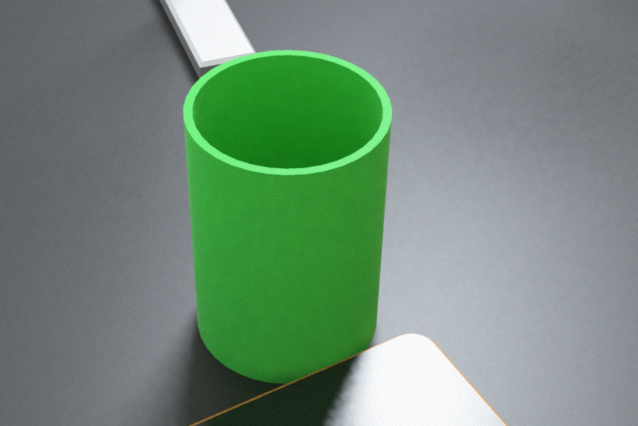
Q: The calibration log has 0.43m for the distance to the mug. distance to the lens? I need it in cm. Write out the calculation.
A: Depth ≈ 43.0 cm (given)
No estimate is needed, so the answer is 43.0 cm.
